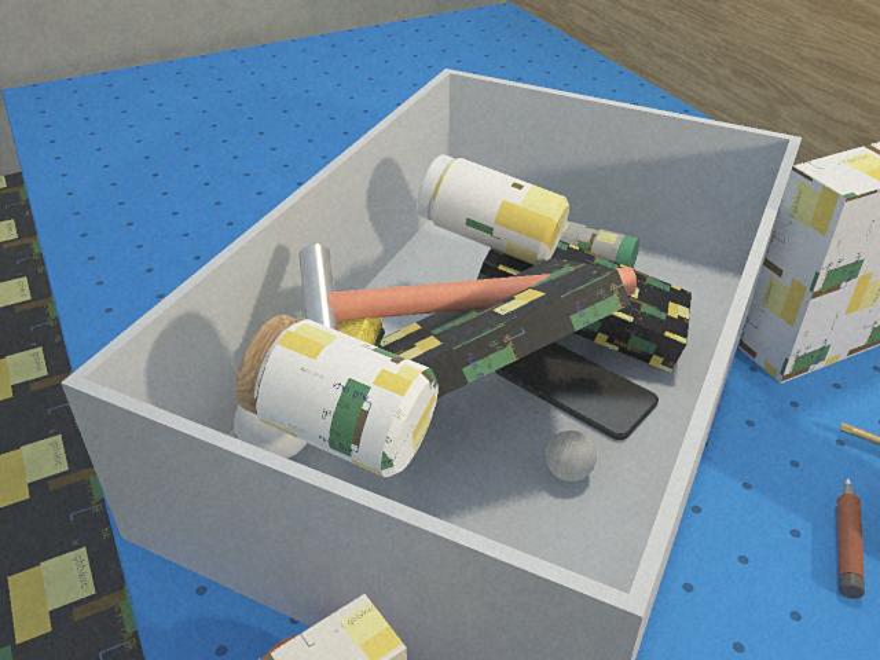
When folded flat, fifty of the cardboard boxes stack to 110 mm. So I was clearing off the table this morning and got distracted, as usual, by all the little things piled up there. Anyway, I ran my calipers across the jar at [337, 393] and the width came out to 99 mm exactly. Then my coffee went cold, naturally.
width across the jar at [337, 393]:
99 mm
